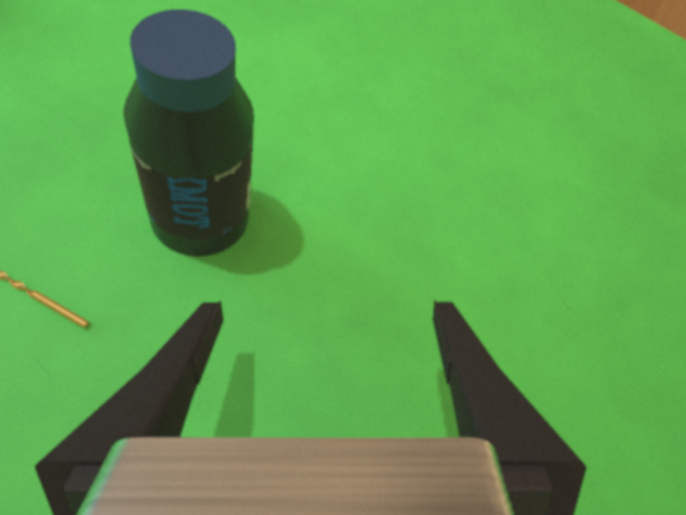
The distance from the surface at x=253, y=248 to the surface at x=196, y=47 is 10 cm.
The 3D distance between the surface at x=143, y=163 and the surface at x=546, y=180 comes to 21 cm.
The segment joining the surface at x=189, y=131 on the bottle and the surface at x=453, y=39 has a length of 23 cm.
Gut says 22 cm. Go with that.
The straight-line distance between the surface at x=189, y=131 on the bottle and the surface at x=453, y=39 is 23 cm.
